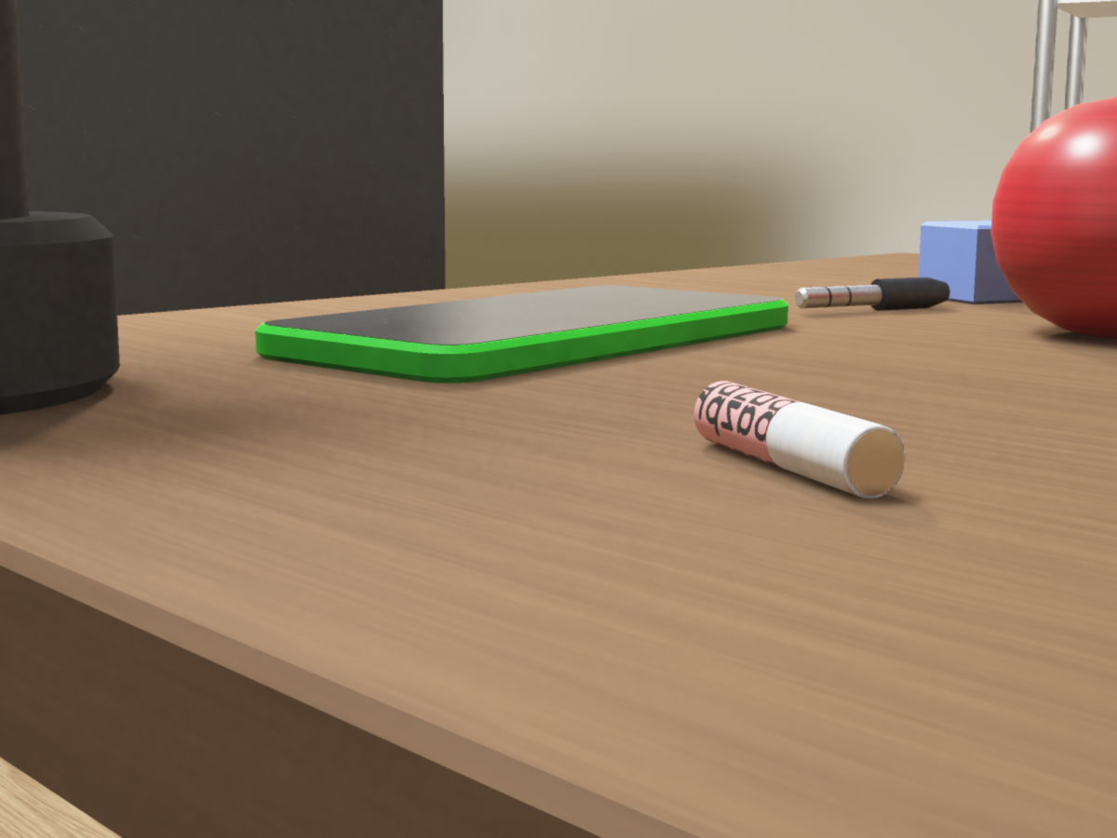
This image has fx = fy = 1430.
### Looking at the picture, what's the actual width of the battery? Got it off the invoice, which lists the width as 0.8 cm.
0.8 cm

